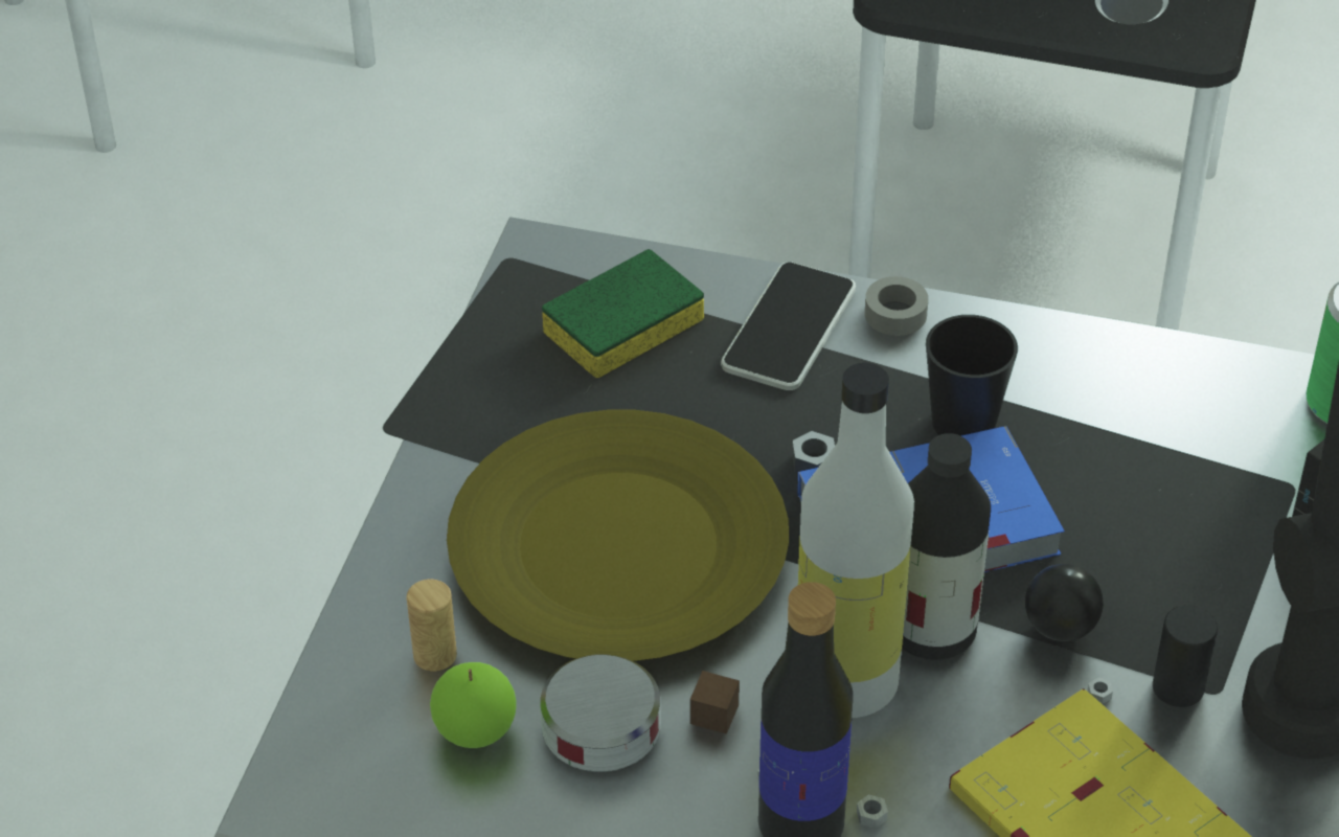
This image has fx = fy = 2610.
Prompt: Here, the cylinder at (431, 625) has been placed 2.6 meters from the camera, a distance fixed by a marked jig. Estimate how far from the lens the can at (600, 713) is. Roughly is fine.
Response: Roughly 2.6 meters.

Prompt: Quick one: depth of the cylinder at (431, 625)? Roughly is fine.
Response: 2.6 meters.

